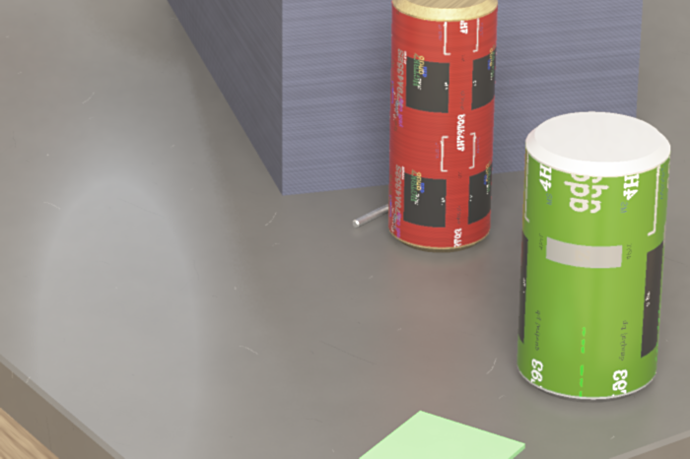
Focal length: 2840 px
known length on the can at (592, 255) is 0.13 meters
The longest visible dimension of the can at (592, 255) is 0.13 meters.
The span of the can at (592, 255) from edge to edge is 0.06 meters.
